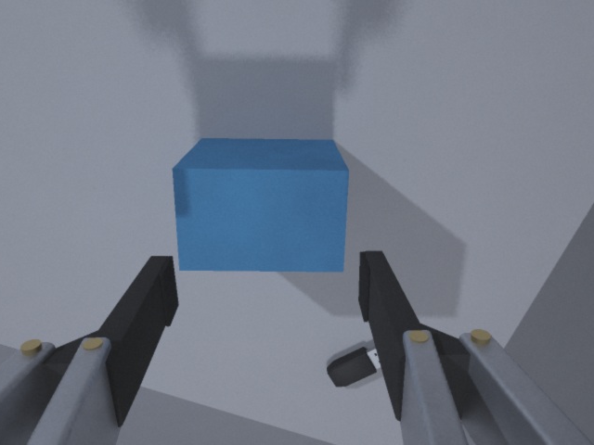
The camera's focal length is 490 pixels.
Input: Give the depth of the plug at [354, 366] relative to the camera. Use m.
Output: Approx. 0.31 meters
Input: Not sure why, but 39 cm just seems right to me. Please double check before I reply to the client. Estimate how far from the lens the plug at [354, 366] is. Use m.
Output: Approx. 0.31 meters
